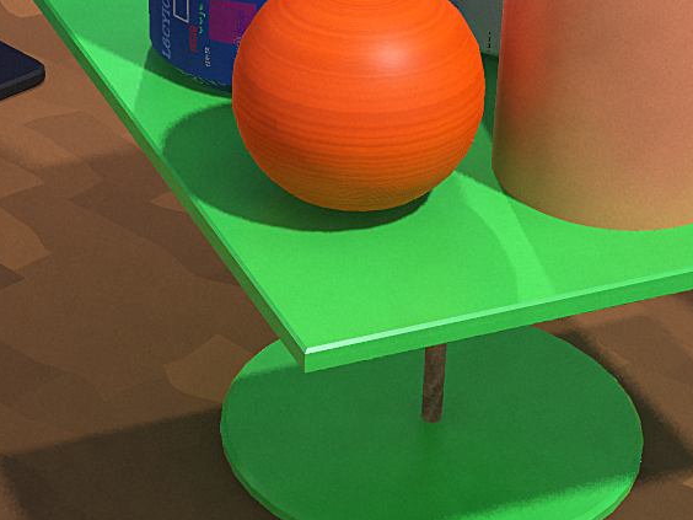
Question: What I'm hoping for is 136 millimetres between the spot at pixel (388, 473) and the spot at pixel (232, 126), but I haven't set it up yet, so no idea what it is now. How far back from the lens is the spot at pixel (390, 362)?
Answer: 813 millimetres

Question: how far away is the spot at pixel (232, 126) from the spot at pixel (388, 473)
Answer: 148 millimetres

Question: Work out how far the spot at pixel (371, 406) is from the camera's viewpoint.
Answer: 788 millimetres

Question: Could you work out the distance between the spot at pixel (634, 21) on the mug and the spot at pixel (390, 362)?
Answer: 249 millimetres

